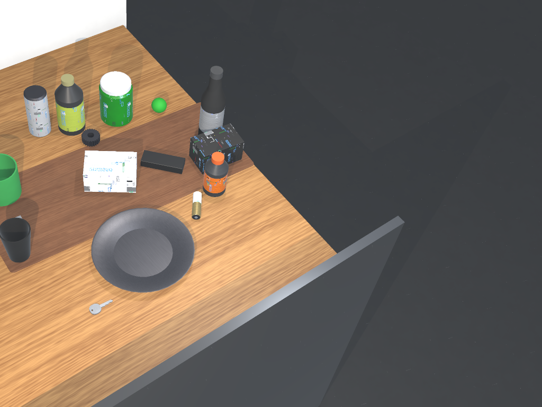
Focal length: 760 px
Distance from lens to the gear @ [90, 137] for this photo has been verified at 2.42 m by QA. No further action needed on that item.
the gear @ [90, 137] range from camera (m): 2.42
